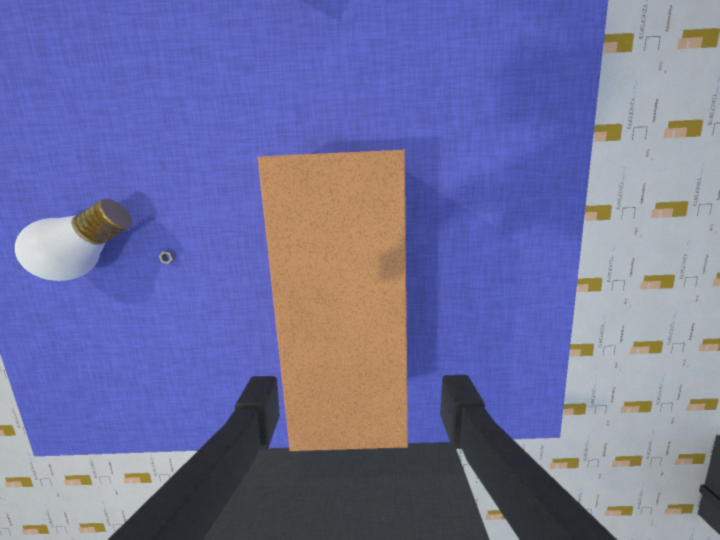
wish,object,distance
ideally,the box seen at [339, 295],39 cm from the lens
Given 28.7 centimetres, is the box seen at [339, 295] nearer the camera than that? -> yep
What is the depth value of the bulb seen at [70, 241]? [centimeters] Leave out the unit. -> 23.4
